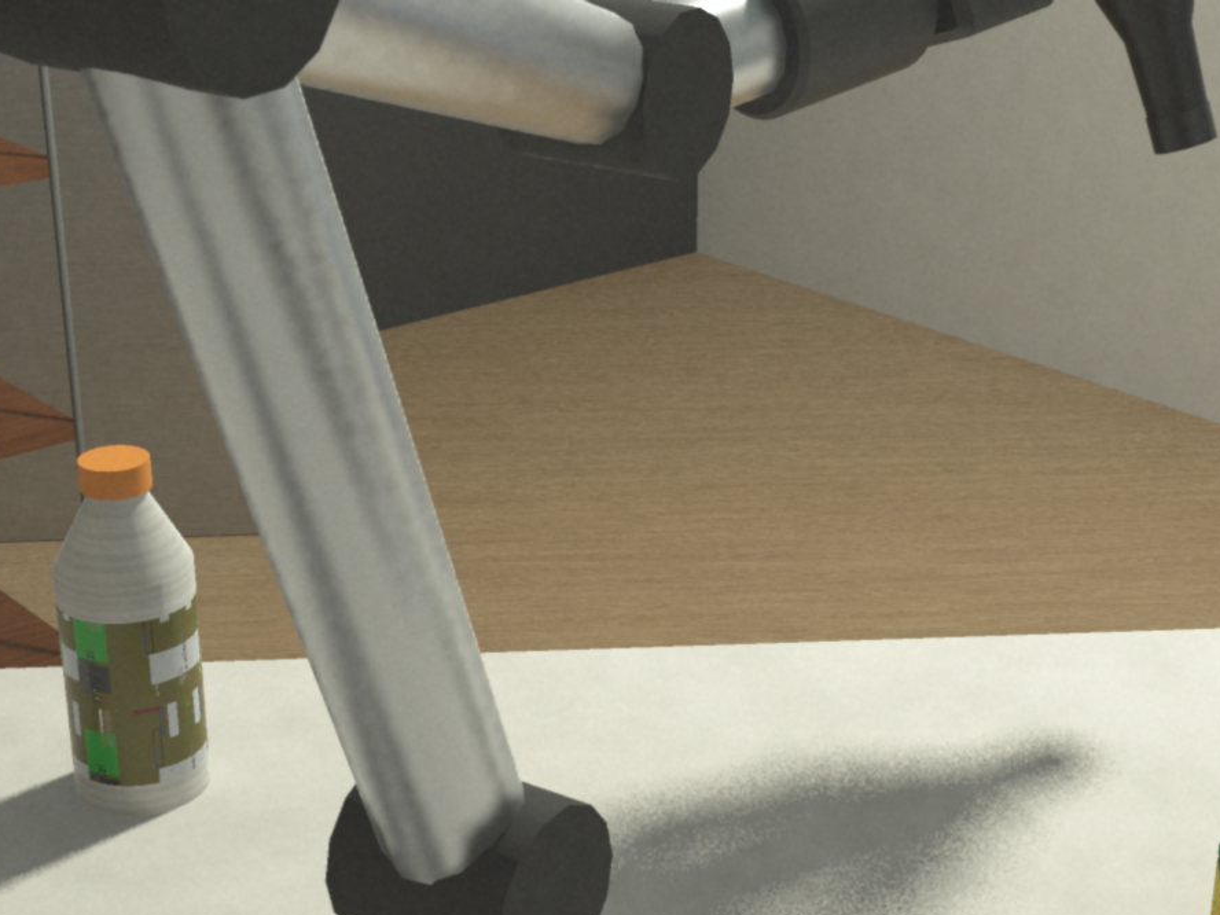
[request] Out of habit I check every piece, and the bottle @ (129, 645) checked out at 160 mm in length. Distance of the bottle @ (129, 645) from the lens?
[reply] The camera is 952 mm from the bottle @ (129, 645).
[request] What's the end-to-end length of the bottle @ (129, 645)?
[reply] The answer is 160 mm.
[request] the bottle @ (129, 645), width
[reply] 57 mm wide.
